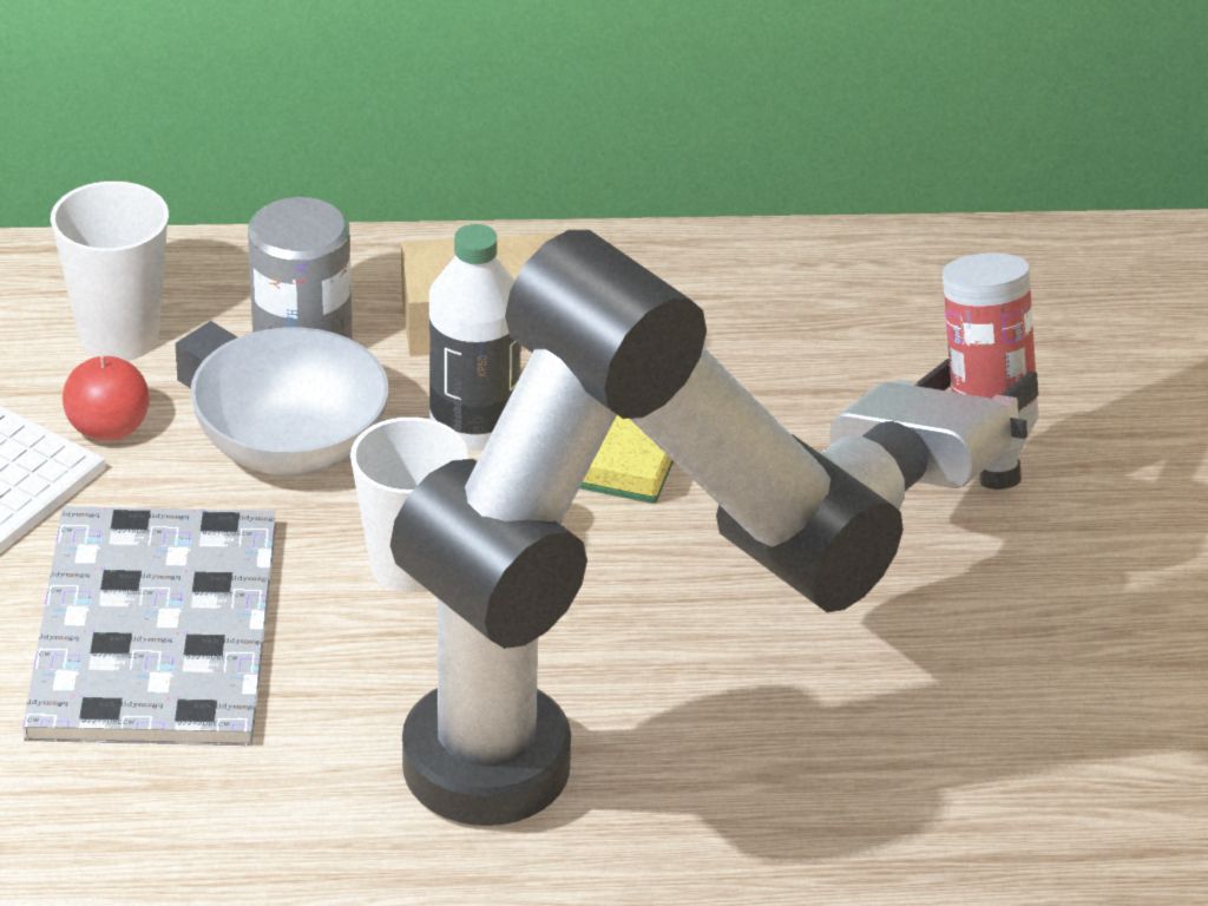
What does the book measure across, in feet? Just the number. 0.5
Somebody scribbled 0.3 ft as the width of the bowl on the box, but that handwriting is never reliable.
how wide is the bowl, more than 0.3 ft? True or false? True.
